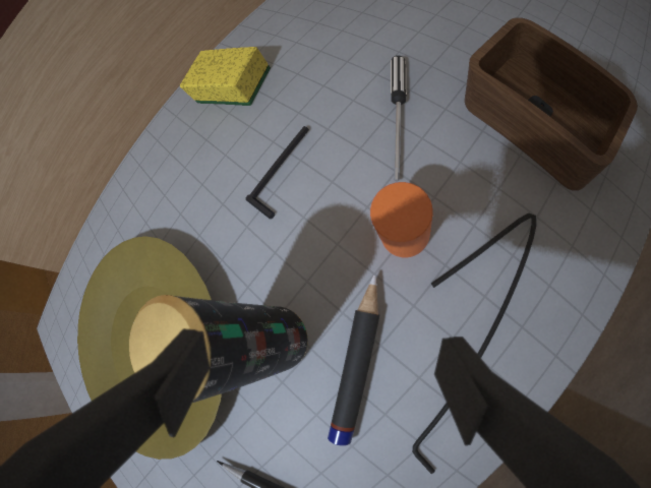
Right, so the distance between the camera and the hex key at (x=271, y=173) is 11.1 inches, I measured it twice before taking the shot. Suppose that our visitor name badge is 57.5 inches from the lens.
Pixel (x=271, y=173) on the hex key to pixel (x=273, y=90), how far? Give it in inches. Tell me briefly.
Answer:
It comes to 4.1 inches.
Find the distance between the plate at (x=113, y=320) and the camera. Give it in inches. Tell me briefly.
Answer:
The camera is 12.1 inches from the plate at (x=113, y=320).
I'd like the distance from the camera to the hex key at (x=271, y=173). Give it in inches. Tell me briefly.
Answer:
The depth is 11.1 inches.
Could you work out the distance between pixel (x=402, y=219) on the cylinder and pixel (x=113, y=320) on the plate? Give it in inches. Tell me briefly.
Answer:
13 inches
